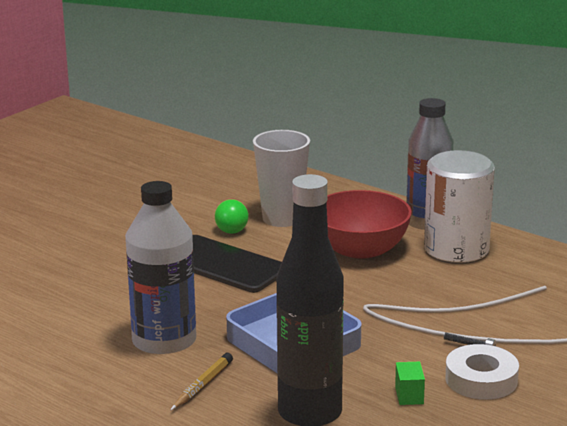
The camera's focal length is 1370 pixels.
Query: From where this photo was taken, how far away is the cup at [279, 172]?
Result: 1.59 m
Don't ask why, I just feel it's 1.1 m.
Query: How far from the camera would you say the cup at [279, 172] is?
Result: 1.59 m
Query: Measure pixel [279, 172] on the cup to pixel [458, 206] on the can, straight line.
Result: 0.22 m
